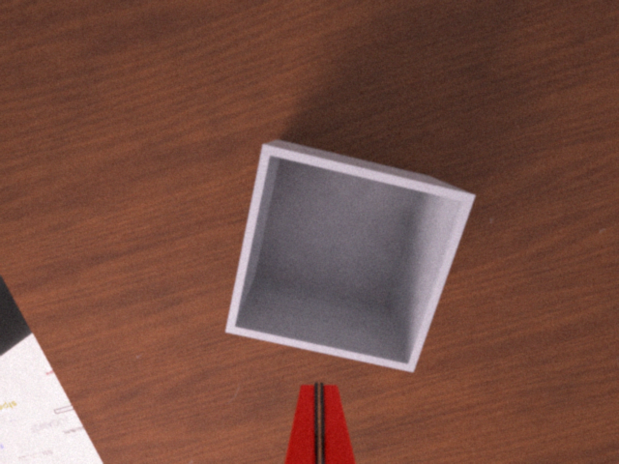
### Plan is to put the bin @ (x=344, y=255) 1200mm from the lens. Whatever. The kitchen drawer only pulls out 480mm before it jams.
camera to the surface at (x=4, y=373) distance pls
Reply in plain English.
I'd estimate 1025mm.

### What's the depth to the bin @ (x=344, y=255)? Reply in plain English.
Roughly 260mm from the viewpoint.

